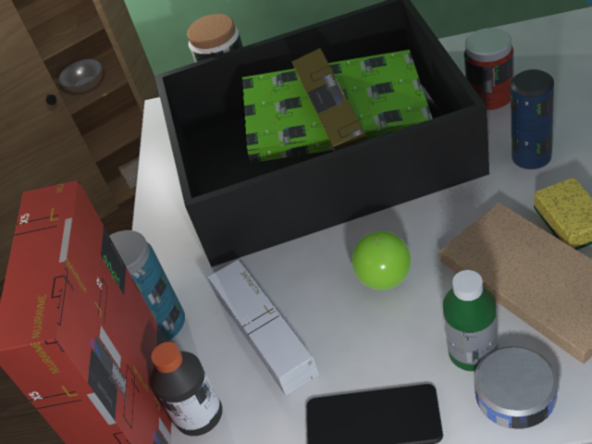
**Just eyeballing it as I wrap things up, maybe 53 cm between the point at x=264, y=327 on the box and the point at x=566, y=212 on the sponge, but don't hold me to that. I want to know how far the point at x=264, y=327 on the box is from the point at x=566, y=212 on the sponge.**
About 39.7 cm apart.

